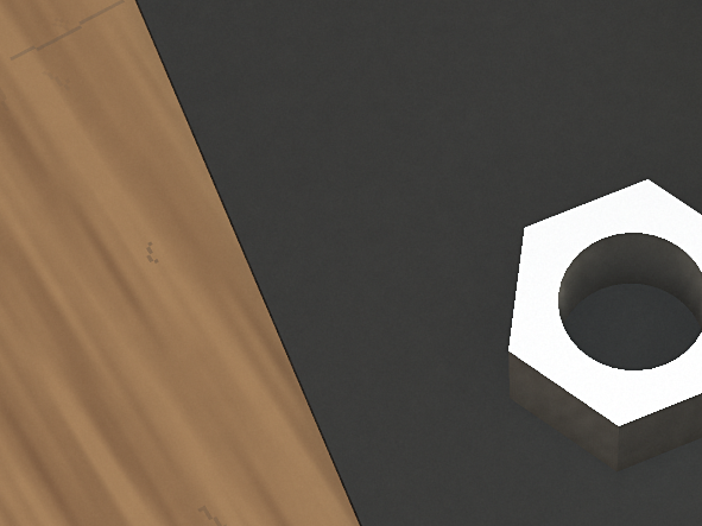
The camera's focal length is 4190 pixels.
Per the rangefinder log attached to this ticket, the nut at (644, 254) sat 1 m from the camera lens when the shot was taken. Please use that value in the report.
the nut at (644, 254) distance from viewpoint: 1 m
